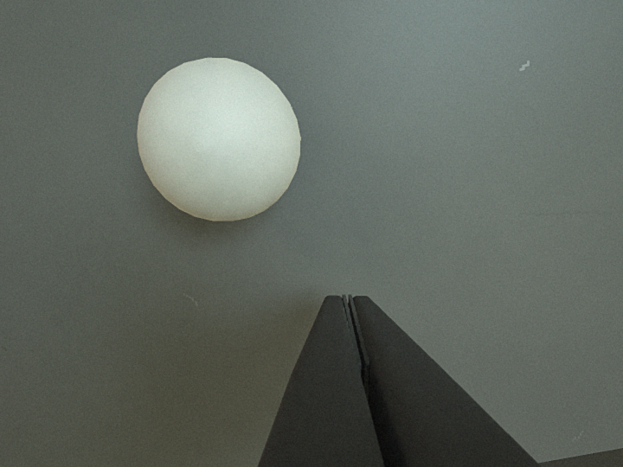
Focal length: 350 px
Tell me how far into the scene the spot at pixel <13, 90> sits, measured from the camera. 10.6 cm.
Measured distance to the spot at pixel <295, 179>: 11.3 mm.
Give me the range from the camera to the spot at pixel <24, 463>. 14.6 cm.
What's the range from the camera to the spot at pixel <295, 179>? Roughly 11.3 cm. The 11.3 mm figure must have the wrong number or unit.
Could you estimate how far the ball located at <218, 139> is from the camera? 7.1 cm.
